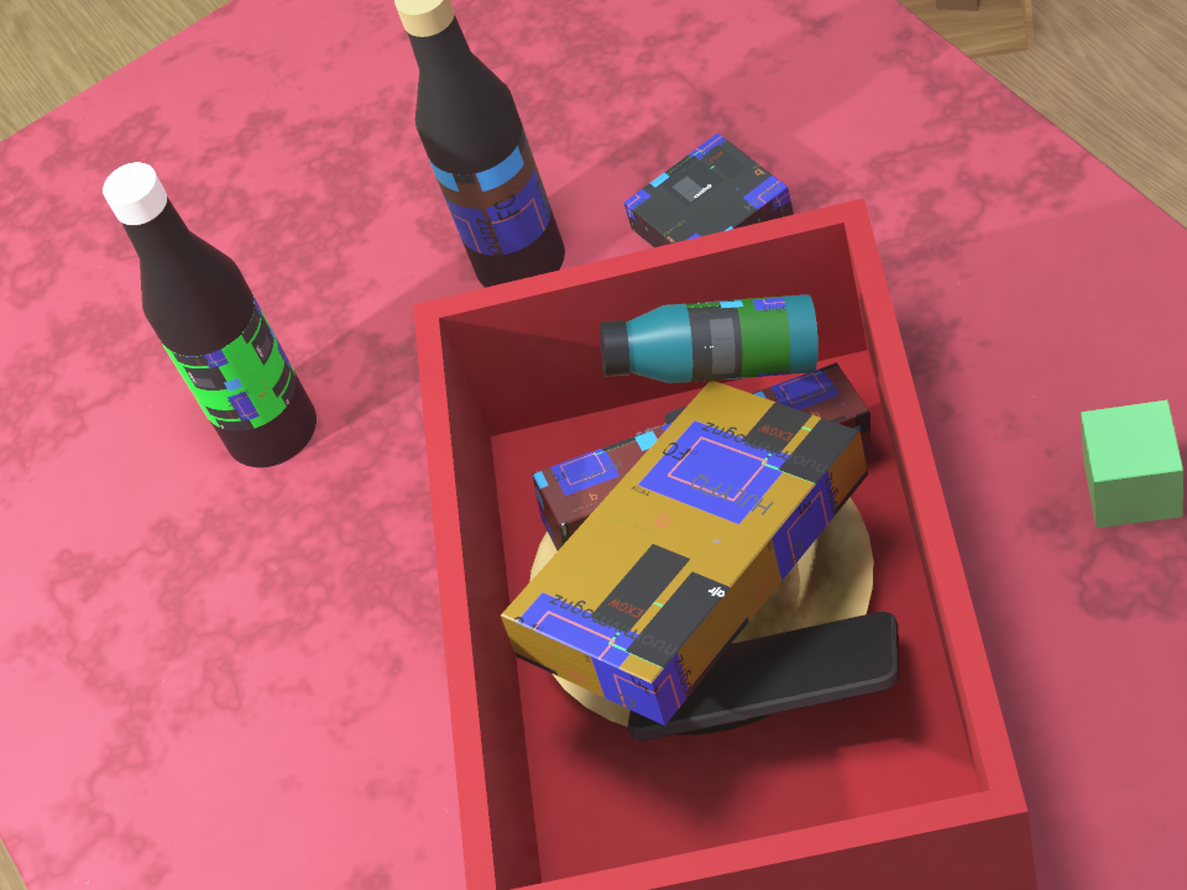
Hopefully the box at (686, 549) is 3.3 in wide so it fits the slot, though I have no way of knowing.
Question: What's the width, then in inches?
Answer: 4 in.

